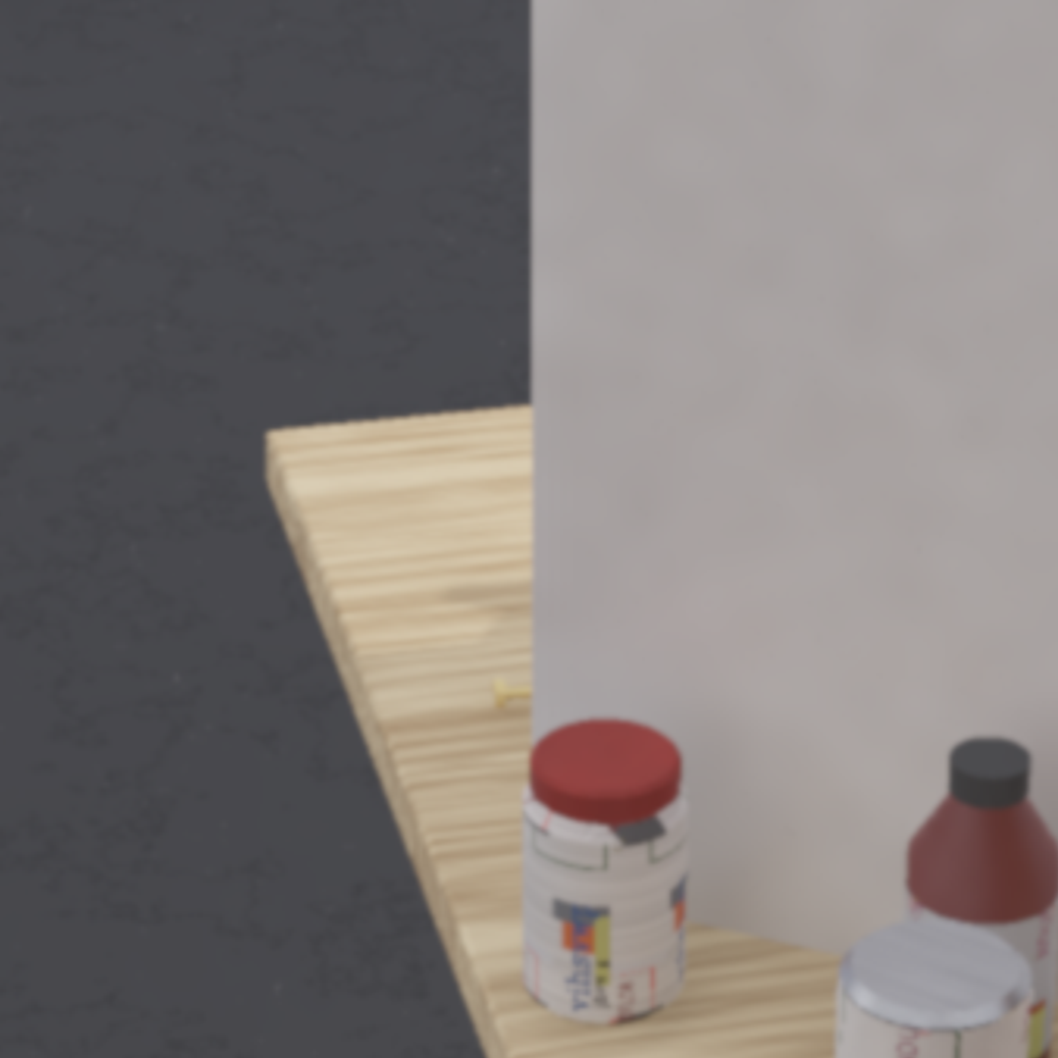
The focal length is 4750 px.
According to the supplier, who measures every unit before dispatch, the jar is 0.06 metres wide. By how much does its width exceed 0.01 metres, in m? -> 0.05 metres.
